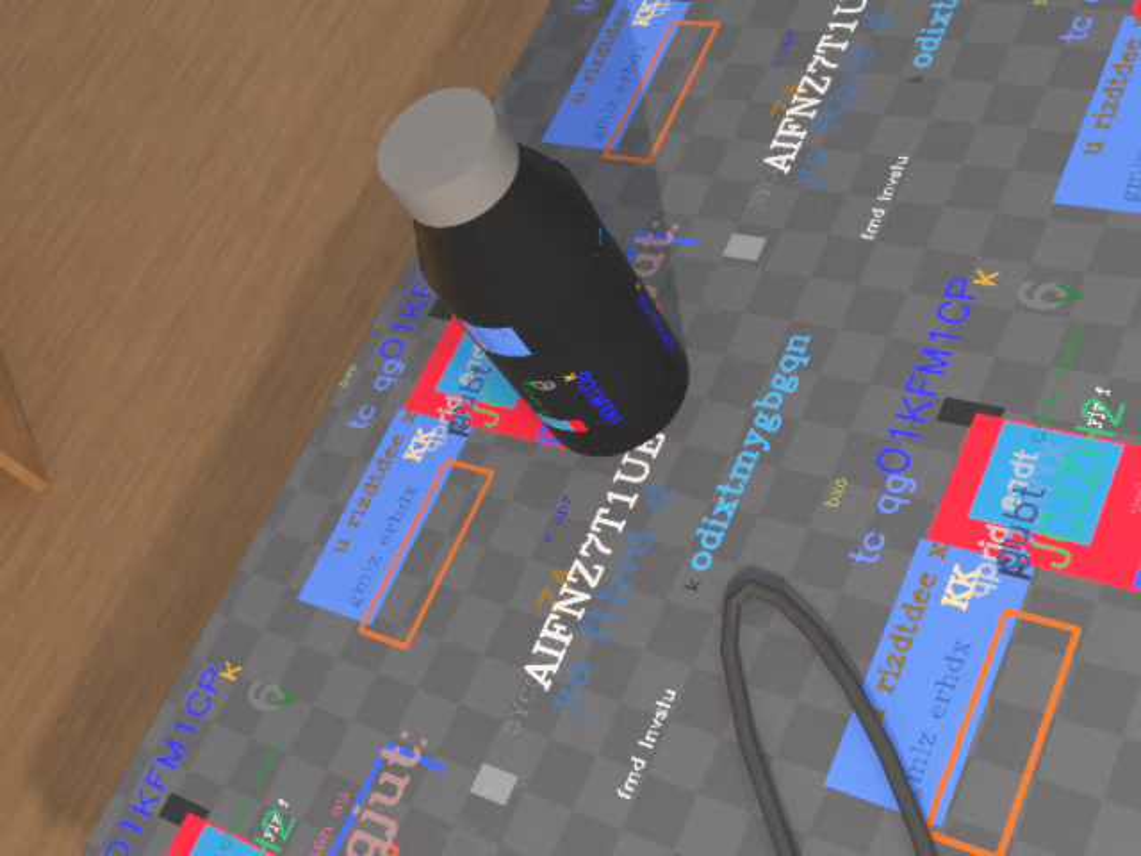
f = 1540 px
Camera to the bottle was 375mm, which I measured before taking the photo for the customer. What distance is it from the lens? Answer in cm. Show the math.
Distance ≈ 37.5 cm (as stated)
So the depth is 37.5 cm.
